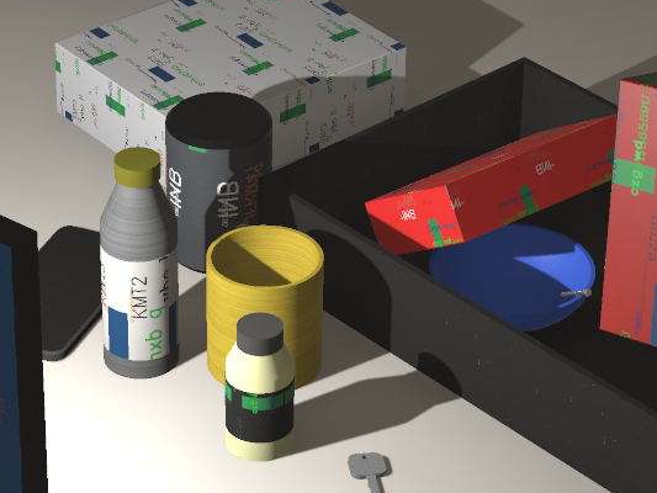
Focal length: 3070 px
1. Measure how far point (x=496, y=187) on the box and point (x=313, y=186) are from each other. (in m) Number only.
0.15
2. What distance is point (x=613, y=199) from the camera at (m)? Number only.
1.92
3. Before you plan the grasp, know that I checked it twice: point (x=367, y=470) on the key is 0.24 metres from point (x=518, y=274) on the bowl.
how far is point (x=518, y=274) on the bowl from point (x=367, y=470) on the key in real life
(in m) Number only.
0.24
